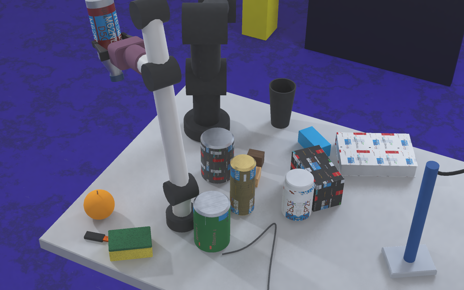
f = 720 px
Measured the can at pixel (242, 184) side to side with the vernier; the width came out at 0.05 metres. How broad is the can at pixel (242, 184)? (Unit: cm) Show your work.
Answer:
Real size = 5.0 cm (from the question)
So the width is 5.0 cm.
